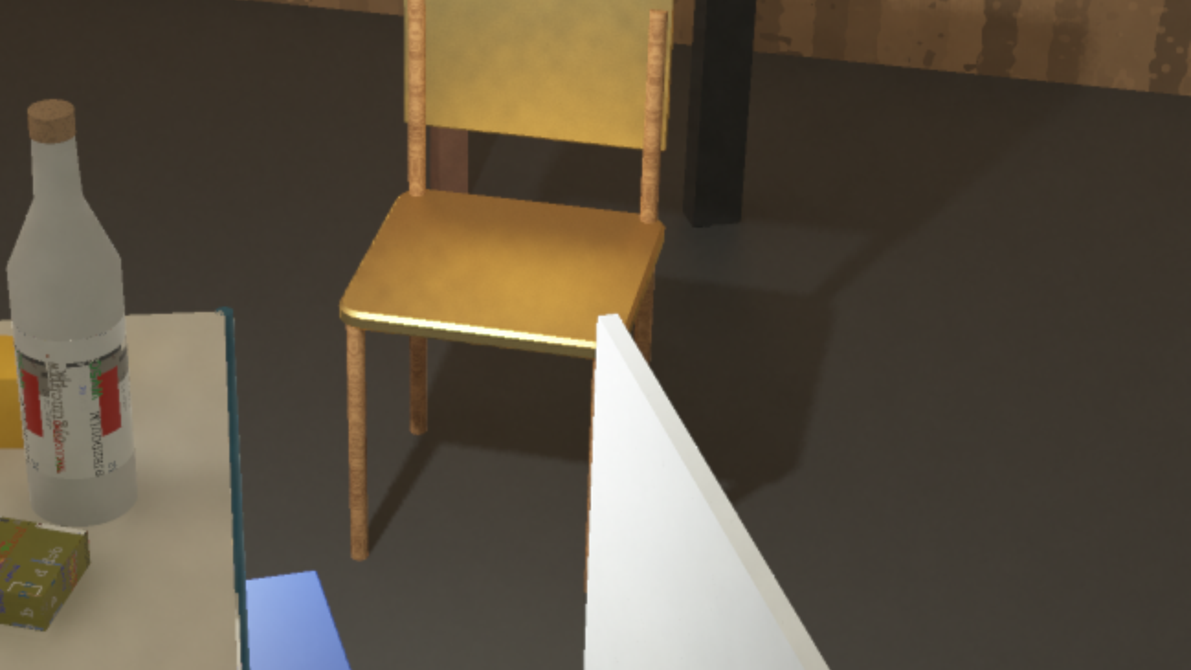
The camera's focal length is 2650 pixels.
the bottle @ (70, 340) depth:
1.76 m.
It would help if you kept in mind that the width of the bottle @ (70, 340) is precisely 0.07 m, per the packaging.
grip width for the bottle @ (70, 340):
0.07 m.
